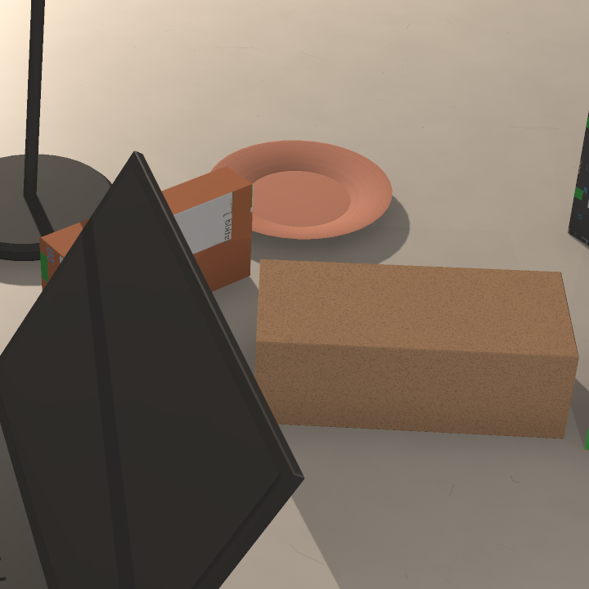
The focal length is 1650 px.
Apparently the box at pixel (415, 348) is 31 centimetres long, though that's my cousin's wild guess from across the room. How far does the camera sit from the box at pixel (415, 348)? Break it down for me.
Real size ~ 22.8 cm
Opposite edges: (256, 340), (578, 356)
Apparent size = sqrt((578 - 256)**2 + (356 - 340)**2) = 322 px
Distance from the camera = focal length * real size / apparent size = 1650 * 22.8 / 322 = 116.8 cm
